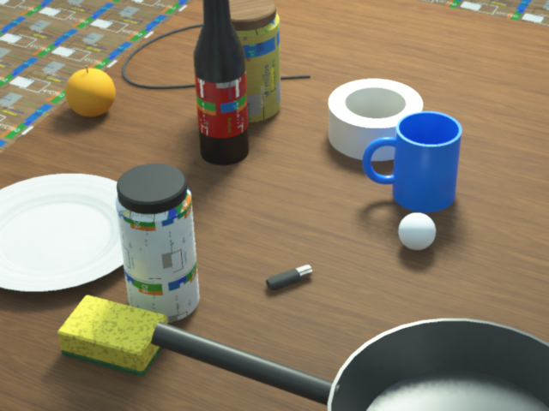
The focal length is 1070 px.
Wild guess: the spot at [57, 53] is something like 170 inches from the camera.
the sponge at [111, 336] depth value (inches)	40
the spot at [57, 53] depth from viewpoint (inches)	126
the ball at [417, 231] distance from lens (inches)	44
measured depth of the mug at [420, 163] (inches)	46
